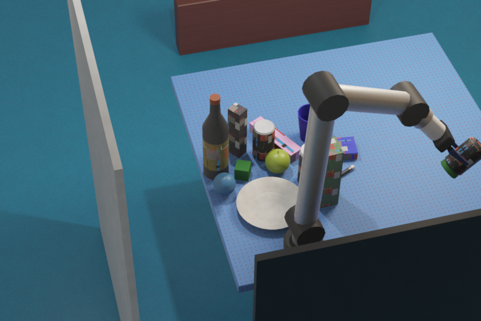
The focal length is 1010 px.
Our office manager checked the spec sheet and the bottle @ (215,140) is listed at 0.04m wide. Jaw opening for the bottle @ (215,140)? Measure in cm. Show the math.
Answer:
Physical size ≈ 4.0 cm (as stated)
No estimate is needed, so the answer is 4.0 cm.
